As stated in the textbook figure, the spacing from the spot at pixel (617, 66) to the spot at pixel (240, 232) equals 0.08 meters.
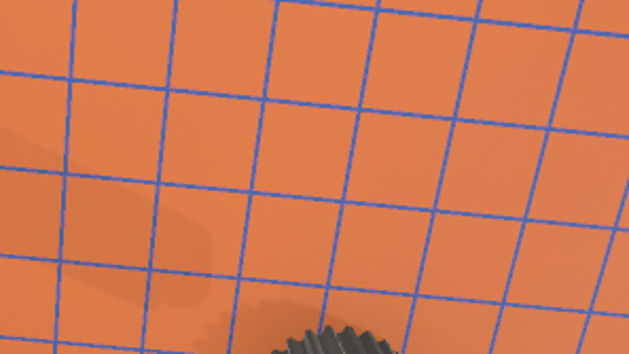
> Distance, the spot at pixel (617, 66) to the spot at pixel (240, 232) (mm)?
Going straight from the spot at pixel (617, 66) to the spot at pixel (240, 232) covers 80 mm.
